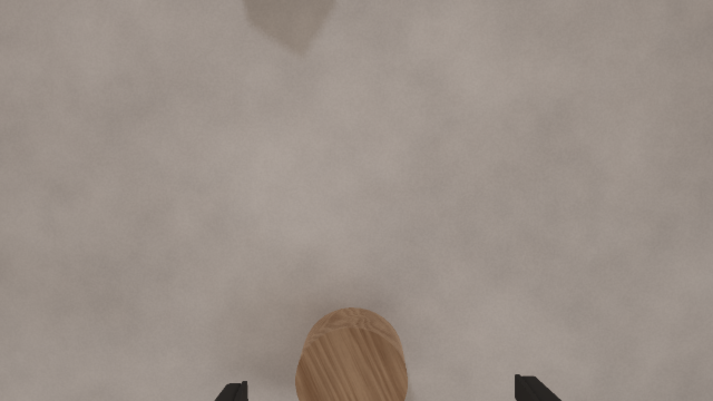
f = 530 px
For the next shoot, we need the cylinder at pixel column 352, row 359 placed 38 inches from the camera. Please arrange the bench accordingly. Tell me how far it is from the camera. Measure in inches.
About 7.3 inches
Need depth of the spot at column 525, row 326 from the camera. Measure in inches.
About 8.2 inches
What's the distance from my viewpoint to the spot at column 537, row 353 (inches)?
About 8.2 inches
